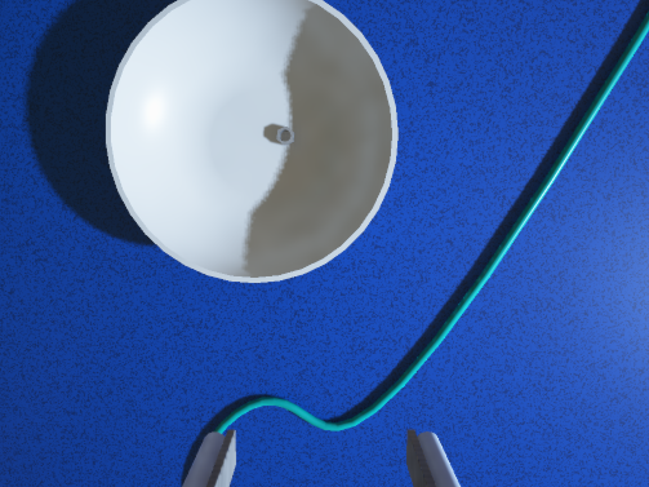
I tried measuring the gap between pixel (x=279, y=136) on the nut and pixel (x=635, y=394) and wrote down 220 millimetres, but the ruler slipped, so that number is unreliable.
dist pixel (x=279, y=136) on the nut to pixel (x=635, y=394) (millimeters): 275
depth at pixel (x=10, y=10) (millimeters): 269
